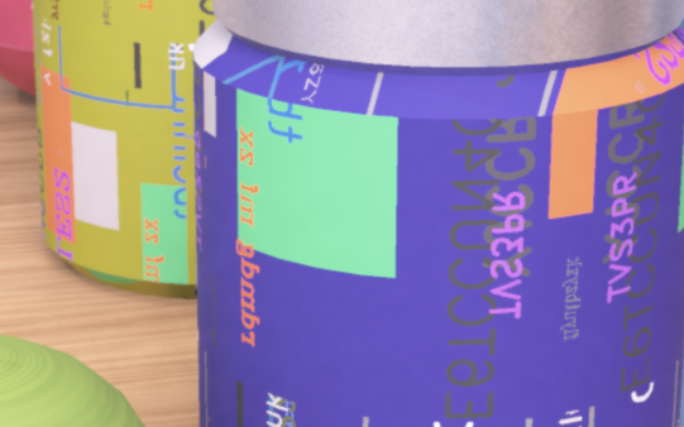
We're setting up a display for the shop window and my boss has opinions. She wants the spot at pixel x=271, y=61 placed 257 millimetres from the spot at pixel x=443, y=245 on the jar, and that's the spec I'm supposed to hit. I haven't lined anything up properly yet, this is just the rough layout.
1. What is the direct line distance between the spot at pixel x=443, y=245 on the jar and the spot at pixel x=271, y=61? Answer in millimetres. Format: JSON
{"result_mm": 39}
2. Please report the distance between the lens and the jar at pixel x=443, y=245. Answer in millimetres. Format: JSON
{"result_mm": 349}
